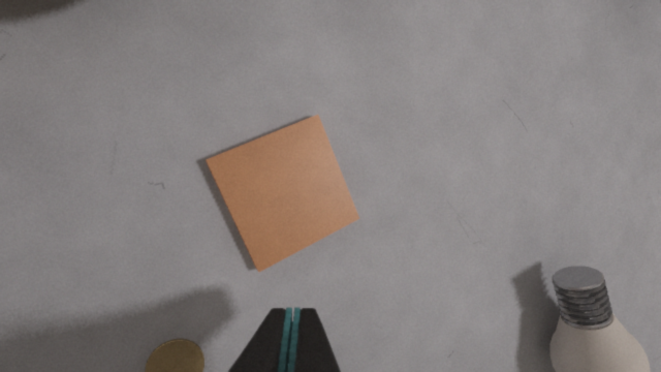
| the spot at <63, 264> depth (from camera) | 13.7cm |
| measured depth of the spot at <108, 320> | 14.3cm |
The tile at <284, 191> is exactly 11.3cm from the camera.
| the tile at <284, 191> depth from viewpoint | 11.3cm |
